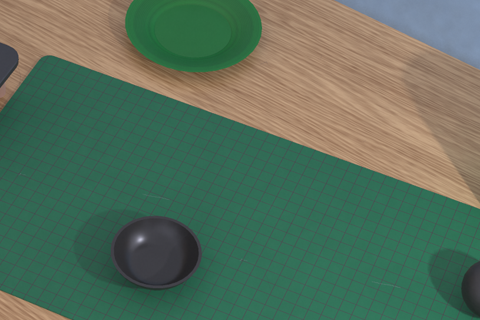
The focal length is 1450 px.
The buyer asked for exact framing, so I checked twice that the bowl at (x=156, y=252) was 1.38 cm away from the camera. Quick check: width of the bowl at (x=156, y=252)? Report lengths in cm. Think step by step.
1.38 cm can't be right, so I'll go by the picture.
Depth ~ 137.7 cm
Edges: (111, 253), (201, 253)
Size in pixels = 201 - 111 = 90 px
Physical size = depth * size in pixels / focal length = 137.7 * 90 / 1450 = 8.5 cm
